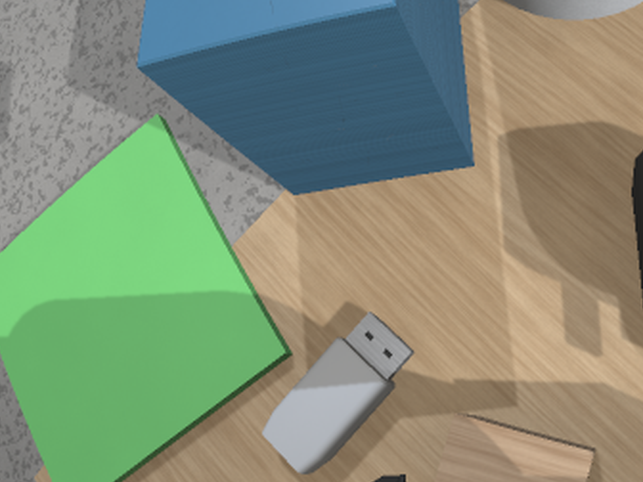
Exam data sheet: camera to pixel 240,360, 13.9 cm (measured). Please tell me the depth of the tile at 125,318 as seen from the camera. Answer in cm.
15.1 cm
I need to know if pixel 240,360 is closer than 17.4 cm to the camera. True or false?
true
